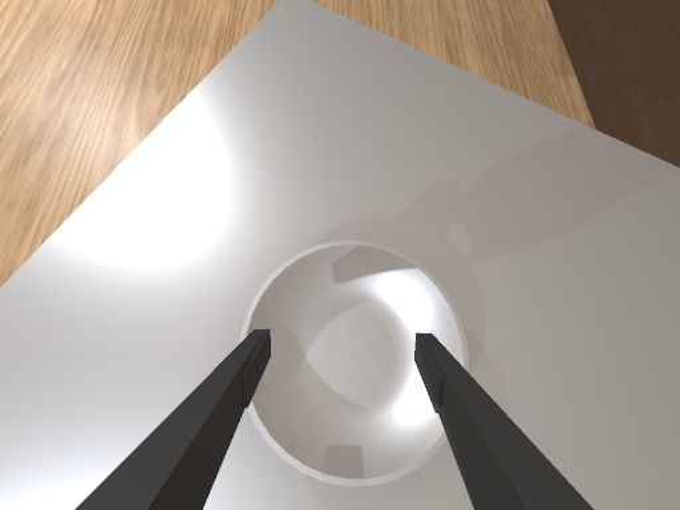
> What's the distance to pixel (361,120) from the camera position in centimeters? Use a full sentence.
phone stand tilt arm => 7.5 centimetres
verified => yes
Measured from the camera, pixel (361,120) is 26.5 centimetres away.
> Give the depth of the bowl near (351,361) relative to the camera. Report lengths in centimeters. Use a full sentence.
The distance from the camera to the bowl near (351,361) is 18.7 centimetres.
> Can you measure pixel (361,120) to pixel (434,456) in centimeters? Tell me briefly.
Straight-line distance, pixel (361,120) to pixel (434,456): 25.2 centimetres.
